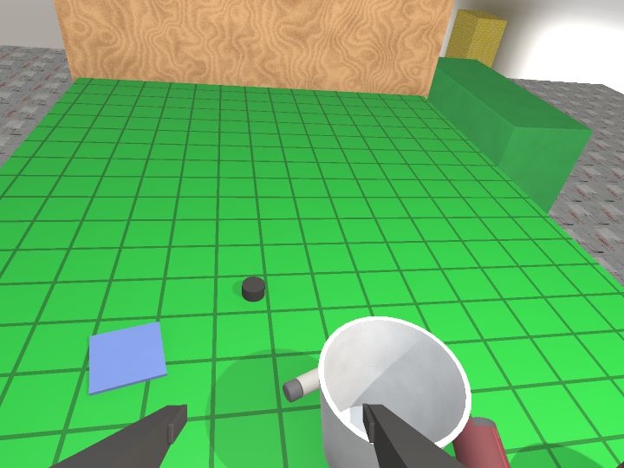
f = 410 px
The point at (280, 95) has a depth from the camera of 856 millimeters.
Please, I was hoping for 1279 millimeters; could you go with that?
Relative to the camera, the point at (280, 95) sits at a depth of 856 millimeters.
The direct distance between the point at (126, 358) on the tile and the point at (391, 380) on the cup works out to 209 millimeters.
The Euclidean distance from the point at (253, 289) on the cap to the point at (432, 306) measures 180 millimeters.
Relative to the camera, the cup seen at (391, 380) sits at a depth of 302 millimeters.
